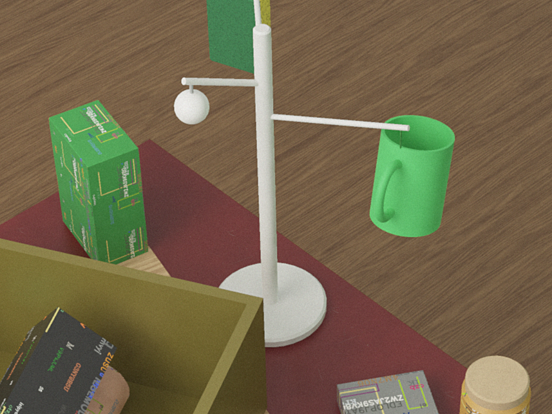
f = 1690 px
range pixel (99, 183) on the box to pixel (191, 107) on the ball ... 0.28 metres
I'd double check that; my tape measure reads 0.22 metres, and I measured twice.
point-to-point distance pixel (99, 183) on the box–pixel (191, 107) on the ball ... 0.22 metres
